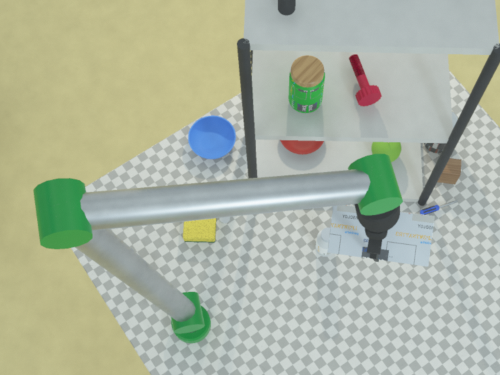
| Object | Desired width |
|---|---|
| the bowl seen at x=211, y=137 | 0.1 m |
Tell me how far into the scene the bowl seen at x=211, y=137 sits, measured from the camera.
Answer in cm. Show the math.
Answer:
True span ≈ 11.4 cm
Endpoints: (188, 137), (235, 137)
Span in pixels = 235 - 188 = 47 px
Focal length ≈ 760 px
Depth = focal length * true span / span in pixels = 760 * 11.4 / 47 = 184.3 cm
